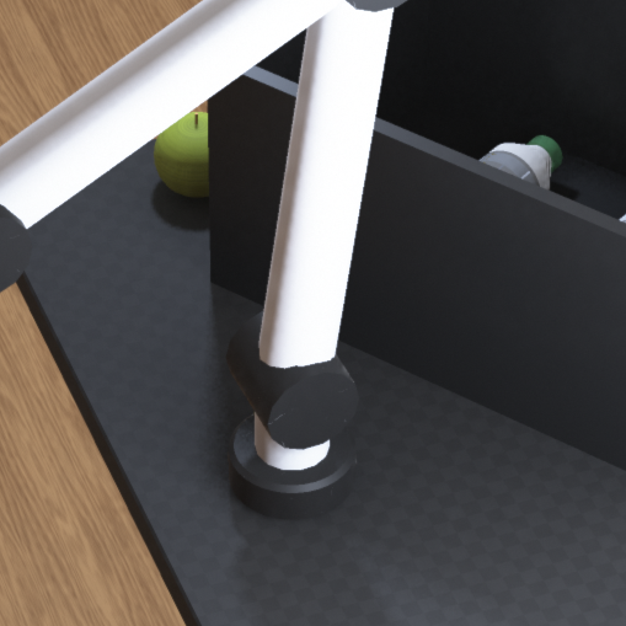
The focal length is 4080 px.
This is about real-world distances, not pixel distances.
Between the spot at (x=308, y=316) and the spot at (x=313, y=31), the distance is 0.8 feet.
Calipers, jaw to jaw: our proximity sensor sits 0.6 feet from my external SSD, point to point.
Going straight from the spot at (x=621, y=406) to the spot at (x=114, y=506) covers 3.9 feet.
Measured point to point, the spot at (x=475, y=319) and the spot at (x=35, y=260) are 1.2 feet apart.
